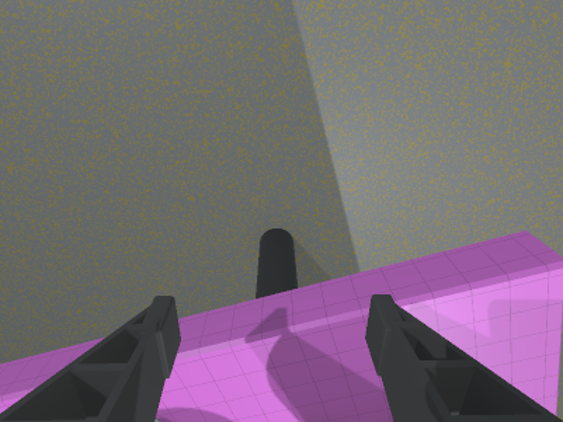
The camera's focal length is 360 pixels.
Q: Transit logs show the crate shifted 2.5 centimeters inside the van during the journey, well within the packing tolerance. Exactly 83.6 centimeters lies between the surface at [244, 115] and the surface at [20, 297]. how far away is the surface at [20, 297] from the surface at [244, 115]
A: 83.6 centimeters.
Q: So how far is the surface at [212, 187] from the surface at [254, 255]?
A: 22 centimeters.
